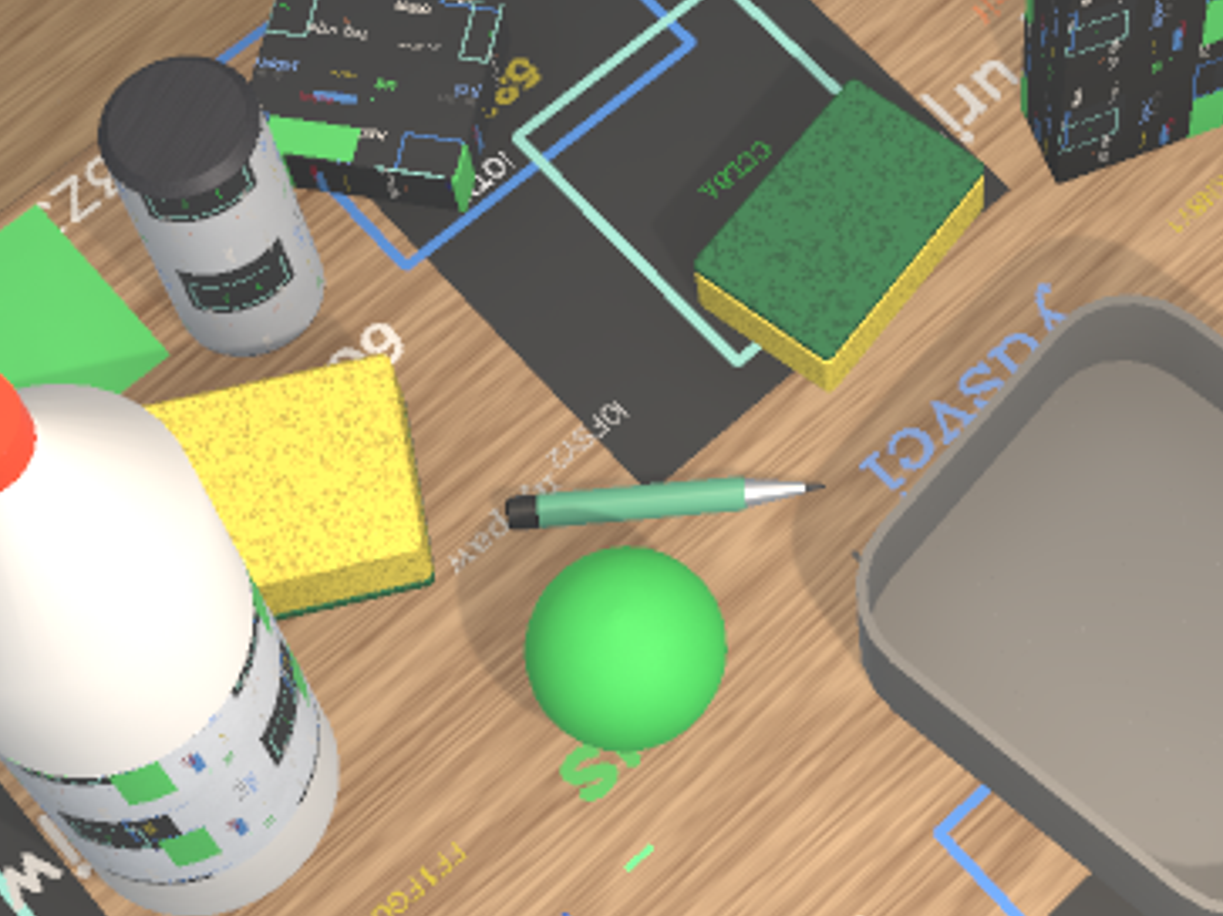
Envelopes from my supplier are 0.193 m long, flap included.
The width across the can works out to 0.052 m.
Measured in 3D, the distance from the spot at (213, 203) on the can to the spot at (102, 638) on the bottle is 0.223 m.
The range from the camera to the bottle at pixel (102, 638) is 0.833 m.
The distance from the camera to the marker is 1.096 m.
